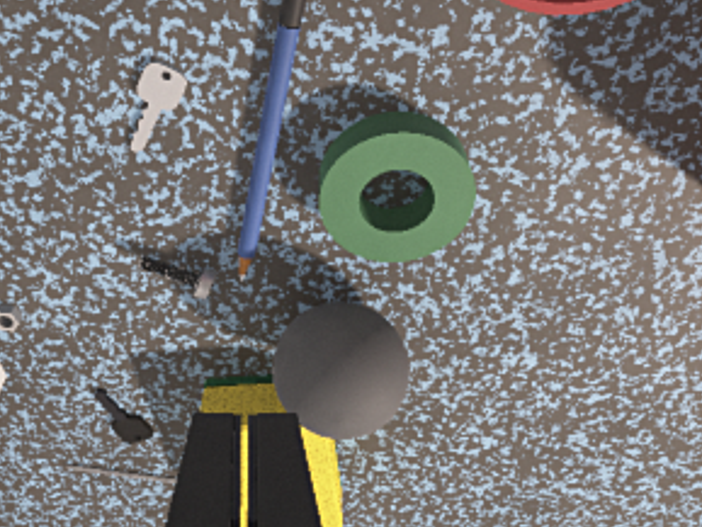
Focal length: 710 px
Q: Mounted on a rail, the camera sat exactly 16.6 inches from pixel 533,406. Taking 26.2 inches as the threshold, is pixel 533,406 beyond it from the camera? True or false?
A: False.
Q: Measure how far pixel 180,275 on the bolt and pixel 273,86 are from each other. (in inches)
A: 4.2 inches.
